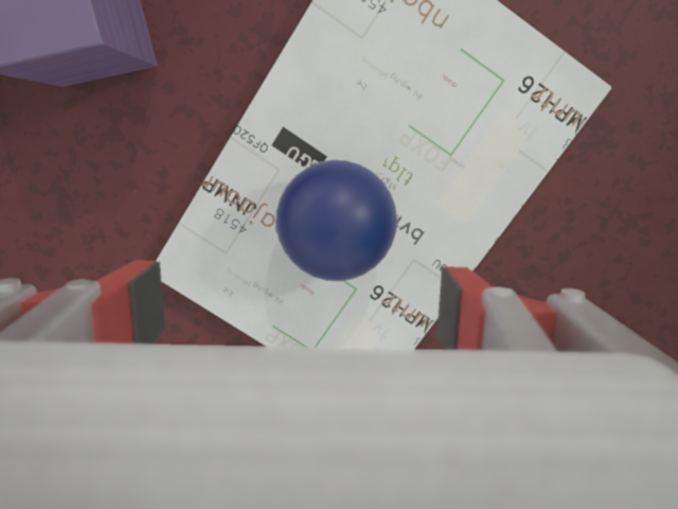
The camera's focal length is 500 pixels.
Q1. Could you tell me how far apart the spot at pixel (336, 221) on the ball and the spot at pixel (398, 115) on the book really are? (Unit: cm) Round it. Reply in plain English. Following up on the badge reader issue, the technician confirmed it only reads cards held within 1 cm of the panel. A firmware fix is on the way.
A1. I'd say 8 cm.

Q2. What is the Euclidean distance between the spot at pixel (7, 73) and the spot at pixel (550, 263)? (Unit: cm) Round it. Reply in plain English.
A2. Close to 28 cm.

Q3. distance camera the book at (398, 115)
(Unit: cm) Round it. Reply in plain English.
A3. 25 cm or so.

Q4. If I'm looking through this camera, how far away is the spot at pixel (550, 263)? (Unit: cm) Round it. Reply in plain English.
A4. It's about 28 cm away.

